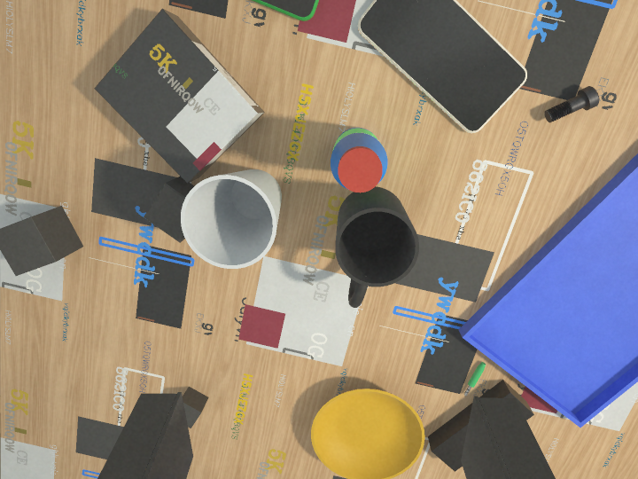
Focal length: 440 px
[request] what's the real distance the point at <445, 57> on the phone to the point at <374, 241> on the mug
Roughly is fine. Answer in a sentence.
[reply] The point at <445, 57> on the phone and the point at <374, 241> on the mug are 18 cm apart.
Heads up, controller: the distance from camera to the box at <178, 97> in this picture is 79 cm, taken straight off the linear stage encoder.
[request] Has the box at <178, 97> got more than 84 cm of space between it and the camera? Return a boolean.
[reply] False
